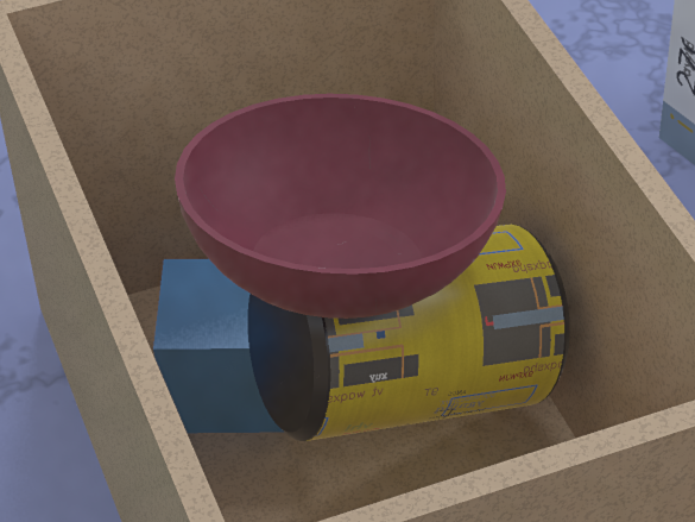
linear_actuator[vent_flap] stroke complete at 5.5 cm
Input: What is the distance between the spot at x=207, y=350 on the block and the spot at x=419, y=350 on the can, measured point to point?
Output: 10.2 cm
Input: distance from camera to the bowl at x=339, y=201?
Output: 73.6 cm
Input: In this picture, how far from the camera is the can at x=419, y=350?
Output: 71.5 cm
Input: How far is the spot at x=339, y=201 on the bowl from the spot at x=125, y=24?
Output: 11.8 cm
